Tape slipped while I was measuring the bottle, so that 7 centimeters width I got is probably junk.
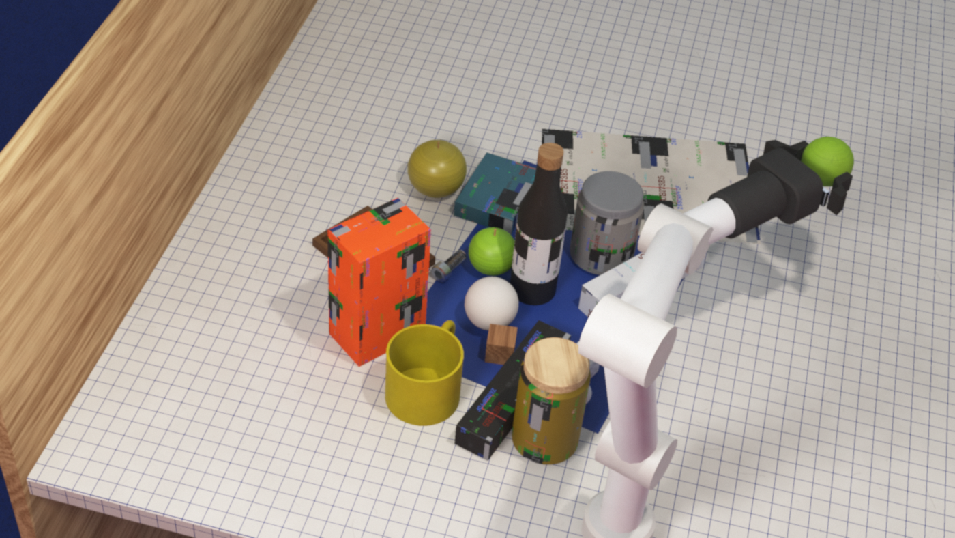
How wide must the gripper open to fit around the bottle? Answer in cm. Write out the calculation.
Distance ≈ 170.5 cm
Opposite edges: (517, 220), (565, 226)
Apparent size = √((565 − 517)² + (226 − 220)²) = 48 px
Focal length ≈ 1410 px
Real size = distance × apparent size / focal length = 170.5 × 48 / 1410 = 5.8 cm
